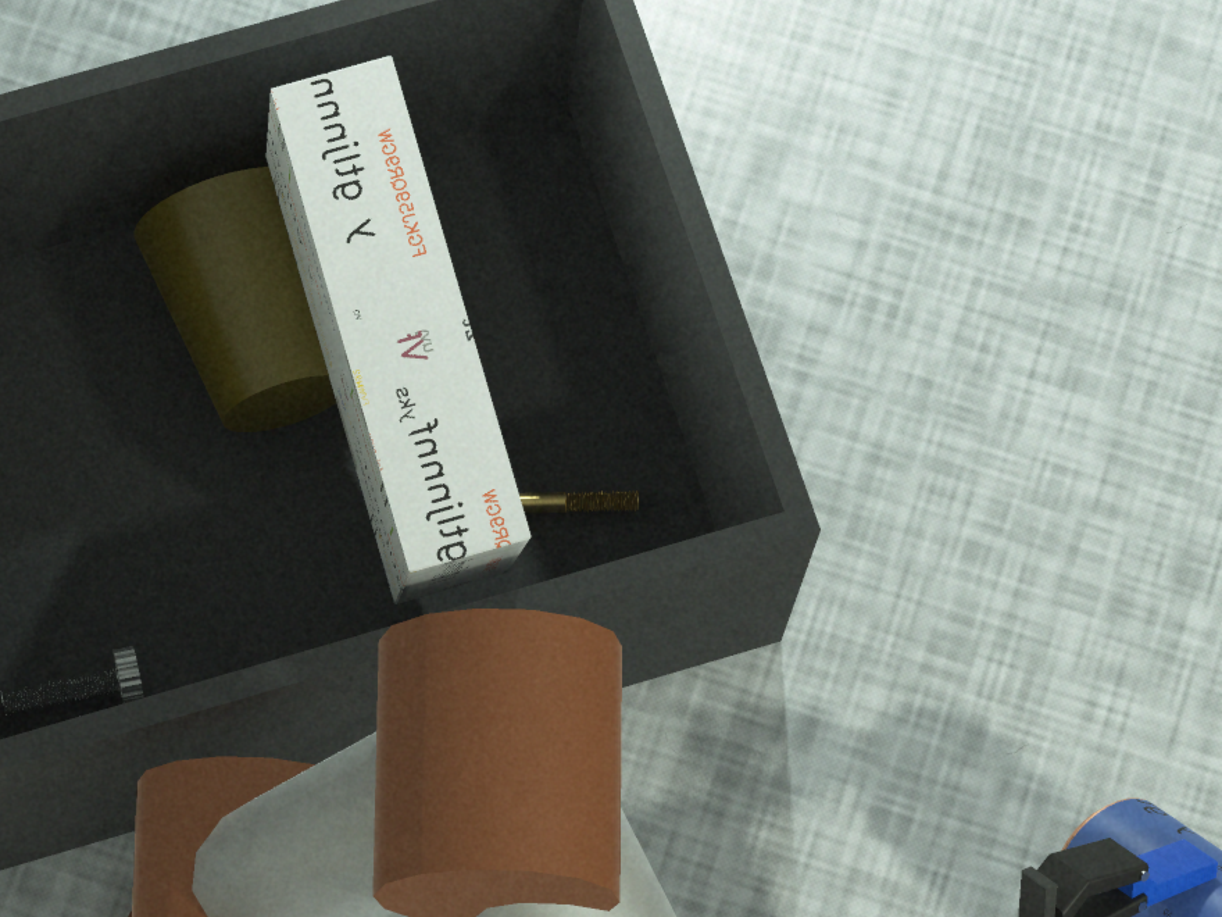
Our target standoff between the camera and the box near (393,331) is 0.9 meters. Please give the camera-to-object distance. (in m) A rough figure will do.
2.1 meters
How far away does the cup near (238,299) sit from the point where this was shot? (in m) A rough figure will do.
2.3 meters
